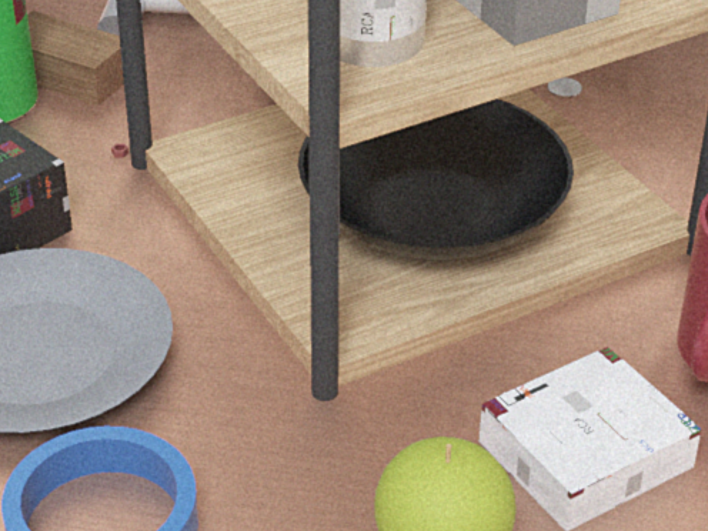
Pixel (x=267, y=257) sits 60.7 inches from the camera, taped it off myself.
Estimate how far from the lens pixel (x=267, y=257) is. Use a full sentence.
Along the camera's viewing axis, pixel (x=267, y=257) is 60.7 inches out.
